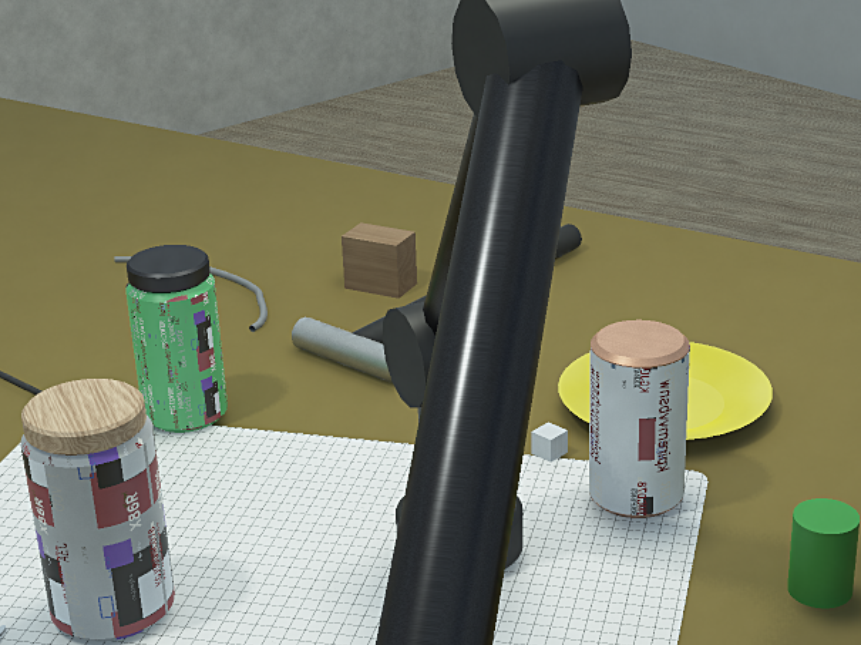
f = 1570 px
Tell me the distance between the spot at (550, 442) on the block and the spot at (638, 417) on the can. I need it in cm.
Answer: 11.7 centimetres
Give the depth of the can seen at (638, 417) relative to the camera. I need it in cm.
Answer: 103.2 centimetres
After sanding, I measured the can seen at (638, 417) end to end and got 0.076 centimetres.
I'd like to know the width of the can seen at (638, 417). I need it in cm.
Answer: 6.4 centimetres
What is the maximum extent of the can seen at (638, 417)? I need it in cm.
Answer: About 13.3 centimetres, going by the photo. Is 0.076 centimetres a typo?
